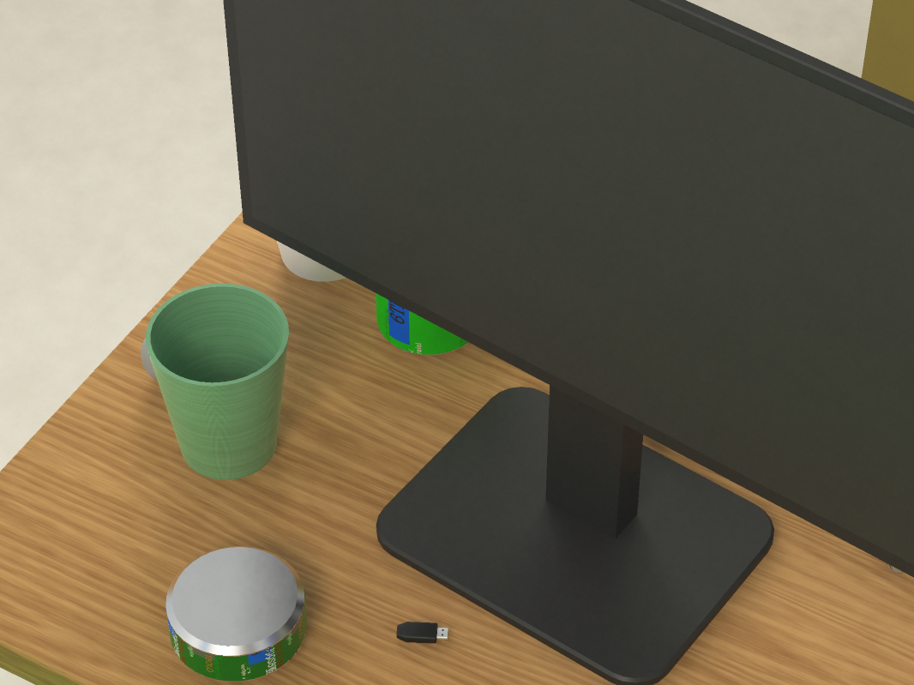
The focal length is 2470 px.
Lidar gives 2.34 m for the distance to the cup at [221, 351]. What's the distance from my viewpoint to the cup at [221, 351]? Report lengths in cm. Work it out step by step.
Distance from the camera ≈ 234.0 cm (from the question)
Answer: 234.0 cm
